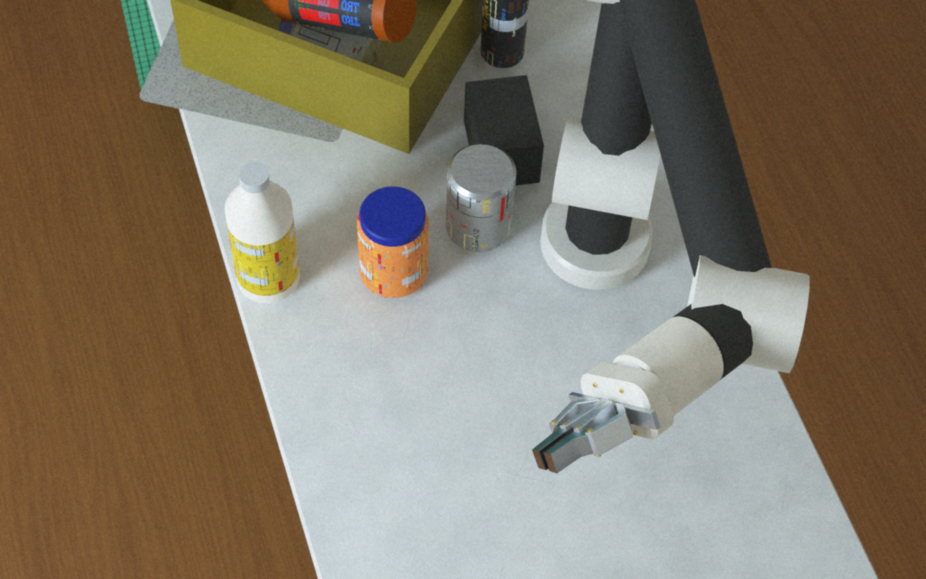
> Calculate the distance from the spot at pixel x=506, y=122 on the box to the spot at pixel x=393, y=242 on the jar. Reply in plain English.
roughly 0.23 m
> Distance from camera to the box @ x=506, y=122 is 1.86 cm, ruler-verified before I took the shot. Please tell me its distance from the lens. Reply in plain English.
About 1.86 m, going by the photo. Is 1.86 cm a typo?
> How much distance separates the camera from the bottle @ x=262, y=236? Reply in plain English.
Estimated at 1.7 m.
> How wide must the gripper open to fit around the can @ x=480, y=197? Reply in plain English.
Something like 0.07 m.
